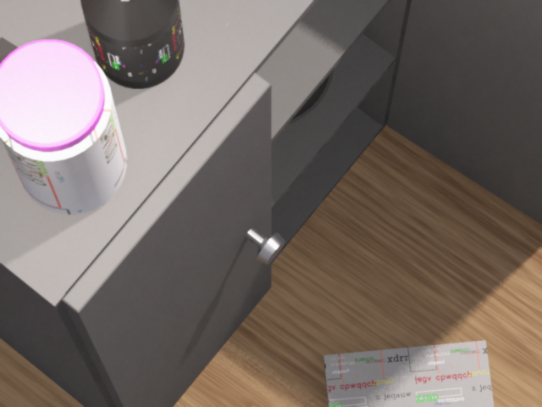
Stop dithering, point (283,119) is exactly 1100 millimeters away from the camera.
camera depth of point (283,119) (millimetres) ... 1100
